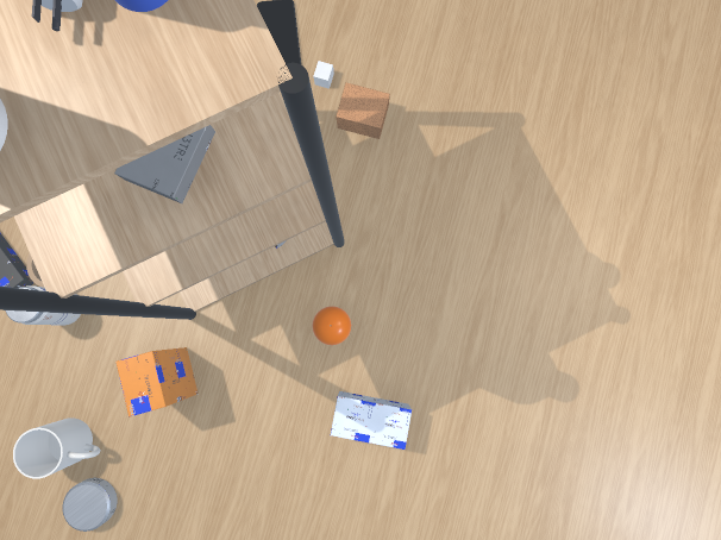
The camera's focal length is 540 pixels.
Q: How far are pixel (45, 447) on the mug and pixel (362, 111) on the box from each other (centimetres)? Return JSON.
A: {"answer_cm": 85}
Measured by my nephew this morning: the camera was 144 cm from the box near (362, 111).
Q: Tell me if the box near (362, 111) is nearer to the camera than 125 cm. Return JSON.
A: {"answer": false}
